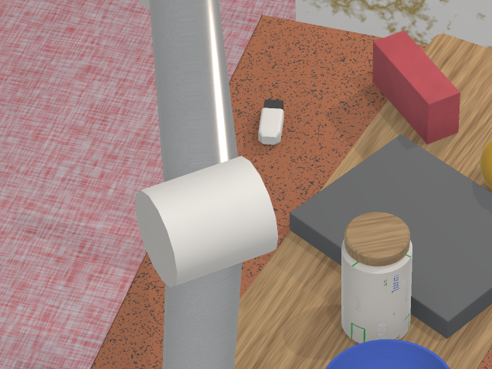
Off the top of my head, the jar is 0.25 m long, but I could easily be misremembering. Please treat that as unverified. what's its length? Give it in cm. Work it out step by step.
Depth: about 238.0 cm
Opposite edges: (376, 212), (376, 339)
Apparent size = 339 - 212 = 127 px
Focal length: about 2490 px
Actual size = depth * apparent size / focal length = 238.0 * 127 / 2490 = 12.1 cm
